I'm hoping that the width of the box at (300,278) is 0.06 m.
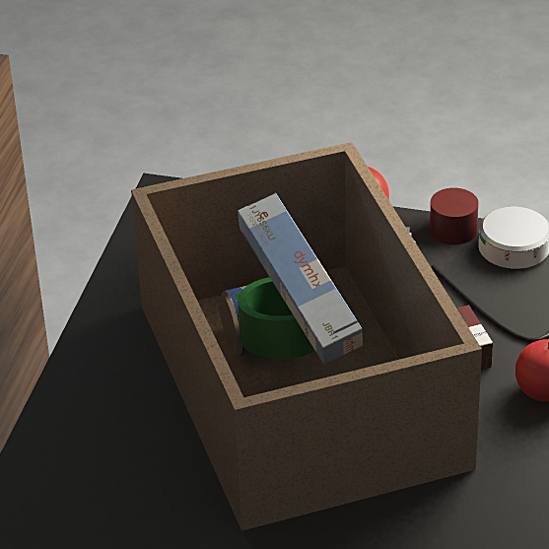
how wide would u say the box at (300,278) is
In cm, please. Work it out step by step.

Depth: about 212.5 cm
Endpoints: (279, 290), (320, 265)
Size in pixels = sqrt((320 - 279)^2 + (290 - 265)^2) = 48 px
Focal length: about 2030 px
True size = depth * size in pixels / focal length = 212.5 * 48 / 2030 = 5.0 cm
